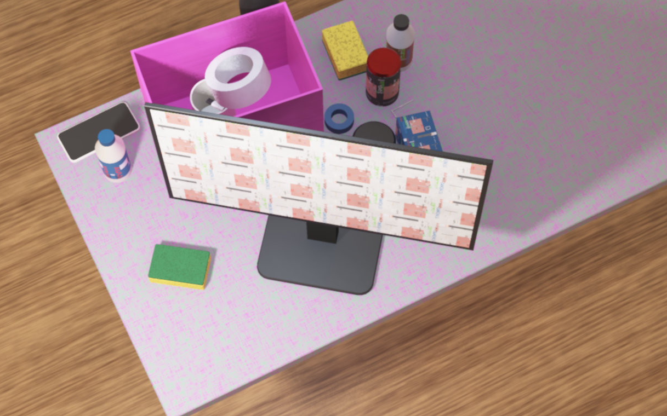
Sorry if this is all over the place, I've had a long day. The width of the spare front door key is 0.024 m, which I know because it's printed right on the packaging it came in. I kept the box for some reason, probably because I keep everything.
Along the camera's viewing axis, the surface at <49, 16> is 3.7 m out.
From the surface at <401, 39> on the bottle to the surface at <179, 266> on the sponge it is 0.61 m.
